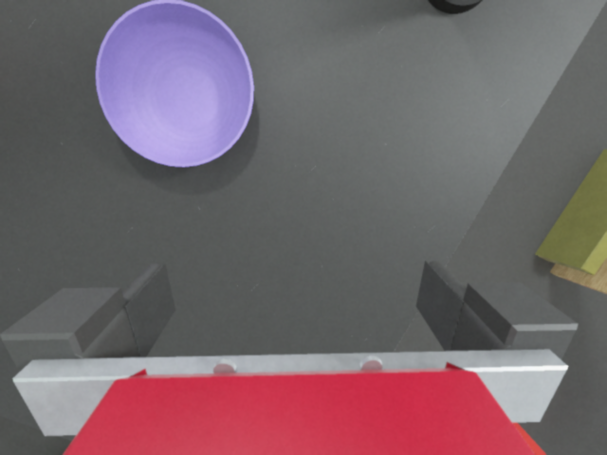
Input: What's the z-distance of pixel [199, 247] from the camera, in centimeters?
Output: Around 35.9cm
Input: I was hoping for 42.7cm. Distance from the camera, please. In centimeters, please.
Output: Around 35.9cm
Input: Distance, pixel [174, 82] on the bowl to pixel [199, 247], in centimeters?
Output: Around 20.4cm
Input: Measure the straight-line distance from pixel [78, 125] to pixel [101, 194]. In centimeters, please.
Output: Around 8.6cm
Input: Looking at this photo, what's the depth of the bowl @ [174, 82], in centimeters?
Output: Around 31.9cm
